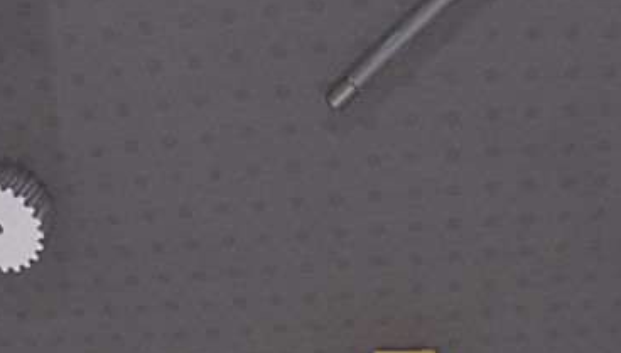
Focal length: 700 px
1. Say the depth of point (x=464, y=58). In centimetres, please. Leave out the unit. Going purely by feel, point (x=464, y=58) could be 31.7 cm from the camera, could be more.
29.5
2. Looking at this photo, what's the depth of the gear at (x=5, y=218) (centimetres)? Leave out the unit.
31.2
